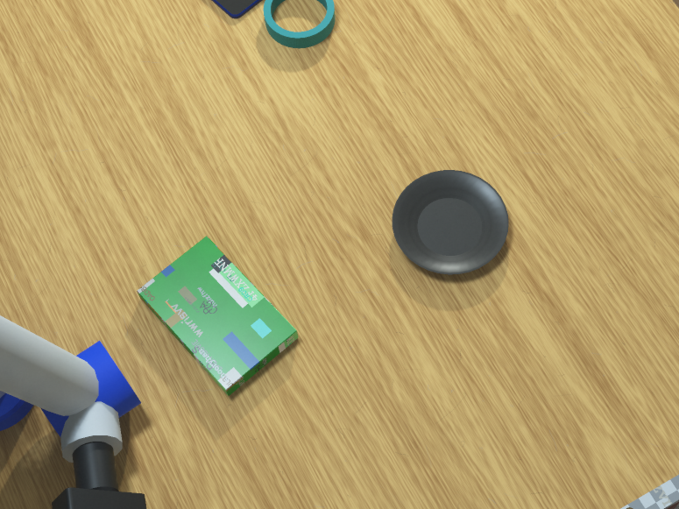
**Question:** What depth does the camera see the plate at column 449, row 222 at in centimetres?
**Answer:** 148

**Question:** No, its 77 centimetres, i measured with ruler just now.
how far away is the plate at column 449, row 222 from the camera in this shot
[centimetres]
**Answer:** 77

